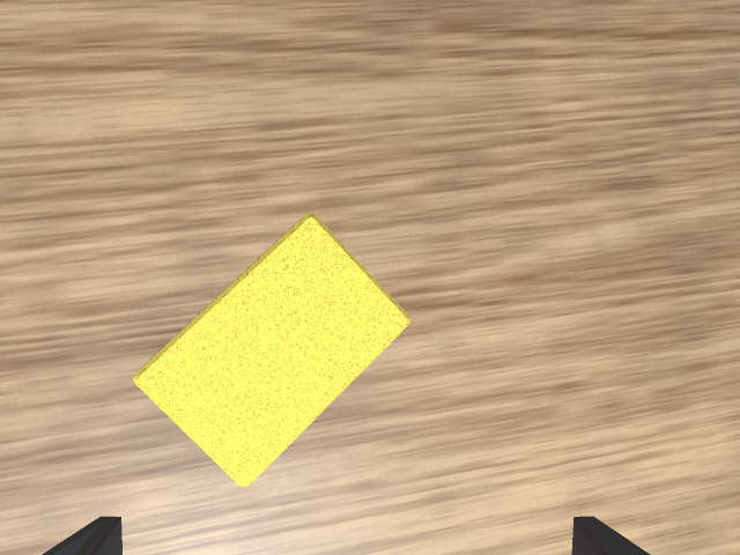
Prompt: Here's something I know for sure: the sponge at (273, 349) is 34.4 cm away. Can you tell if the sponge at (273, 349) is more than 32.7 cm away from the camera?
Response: yes

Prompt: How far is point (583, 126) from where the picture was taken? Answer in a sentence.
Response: The camera is 42 cm from point (583, 126).

